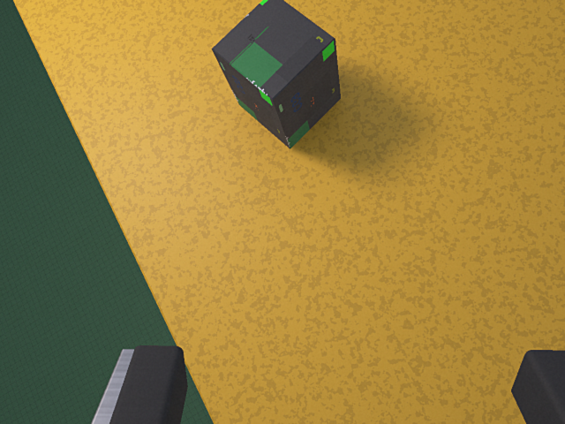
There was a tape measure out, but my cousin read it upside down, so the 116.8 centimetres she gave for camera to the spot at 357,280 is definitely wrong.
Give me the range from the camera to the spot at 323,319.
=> 36.9 centimetres.
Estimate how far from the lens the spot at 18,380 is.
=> 132.5 centimetres.
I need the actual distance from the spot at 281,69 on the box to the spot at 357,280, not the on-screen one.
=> 16.3 centimetres.
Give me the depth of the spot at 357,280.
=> 37.3 centimetres.
